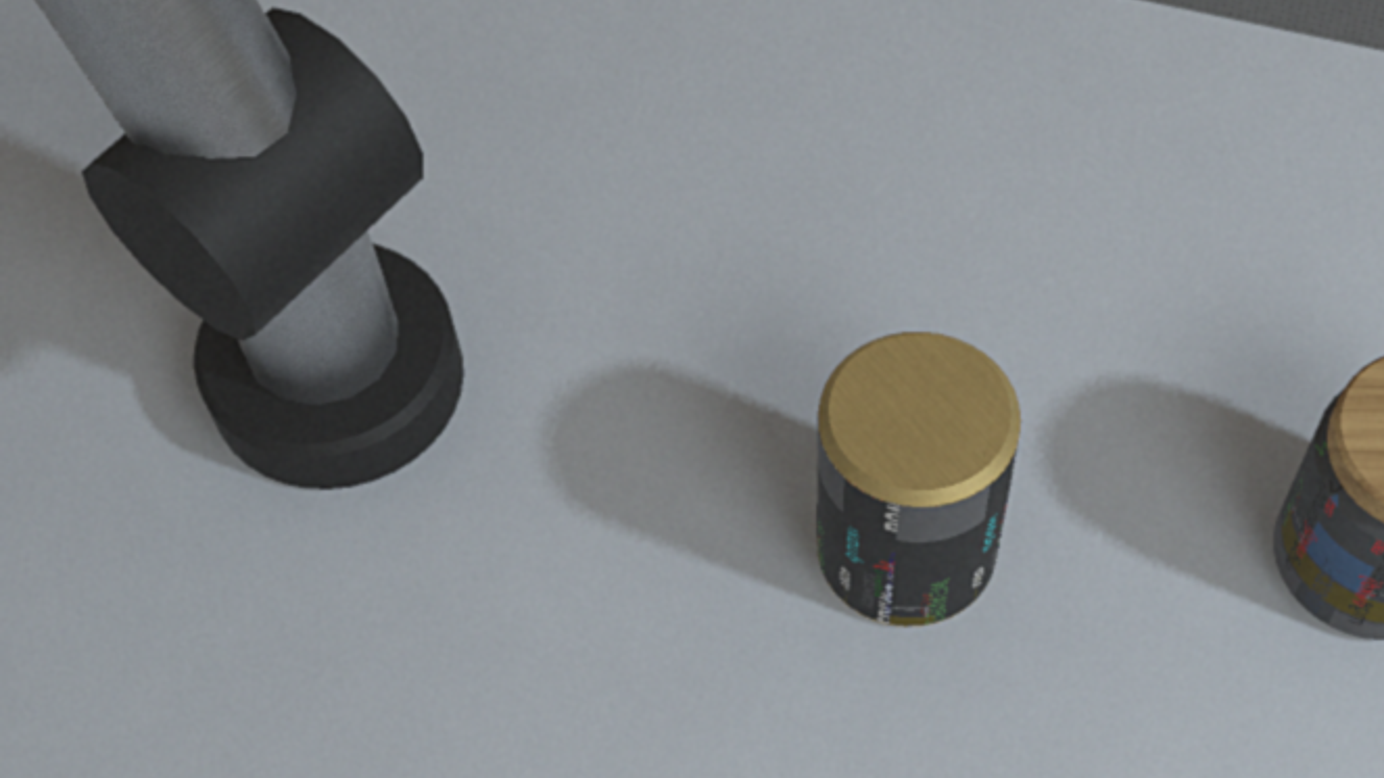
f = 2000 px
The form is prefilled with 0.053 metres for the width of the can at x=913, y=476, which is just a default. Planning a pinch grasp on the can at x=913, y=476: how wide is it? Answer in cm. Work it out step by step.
Depth ≈ 72.9 cm
Endpoints: (817, 479), (1011, 479)
Apparent size = 1011 − 817 = 194 px
Actual size = depth × apparent size ÷ focal length = 72.9 × 194 ÷ 2000 = 7.1 cm
